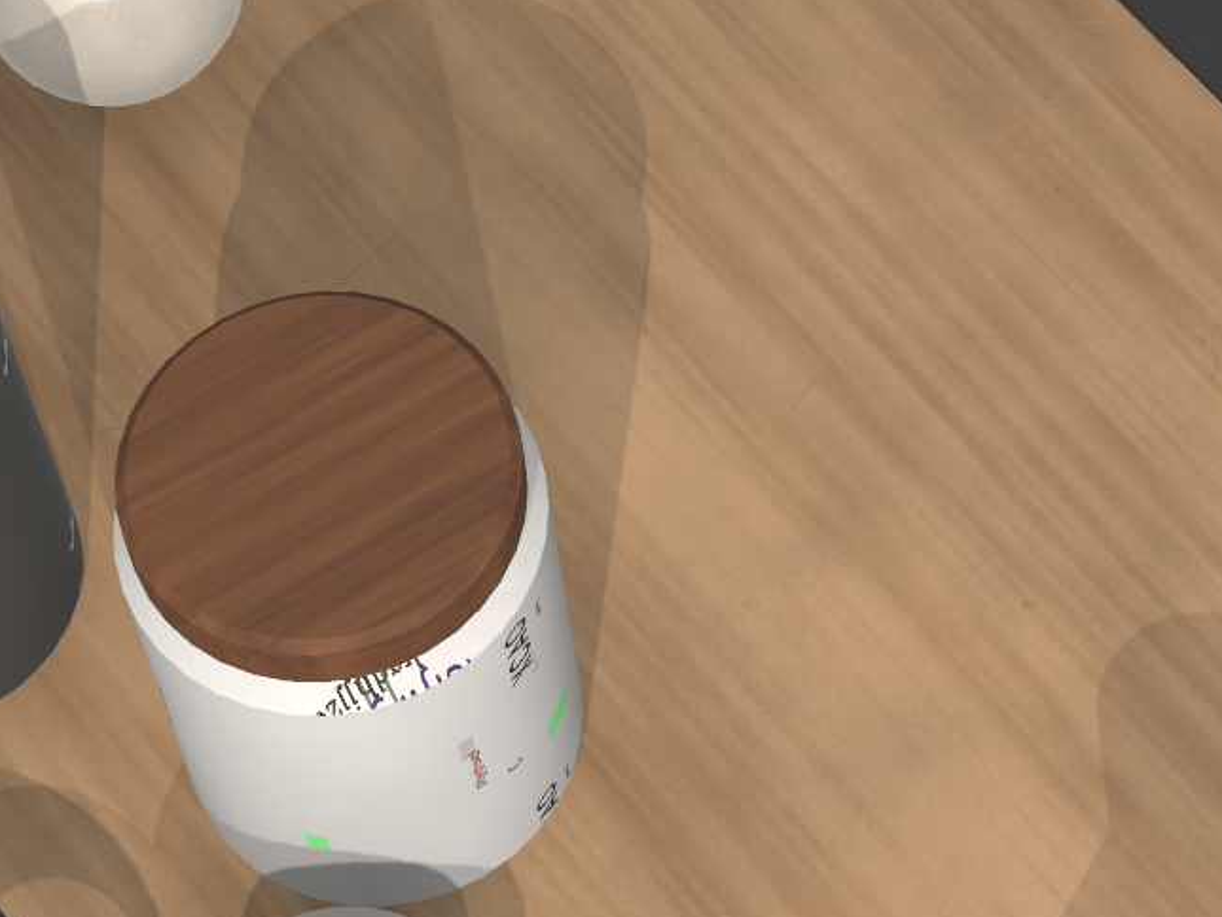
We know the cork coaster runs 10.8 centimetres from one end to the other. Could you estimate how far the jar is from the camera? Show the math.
Real size ≈ 7.4 cm
Opposite edges: (150, 665), (554, 531)
Apparent size = √((554 − 150)² + (665 − 531)²) = 426 px
Focal length ≈ 4490 px
Depth = focal length × real size / apparent size = 4490 × 7.4 / 426 = 78.0 cm
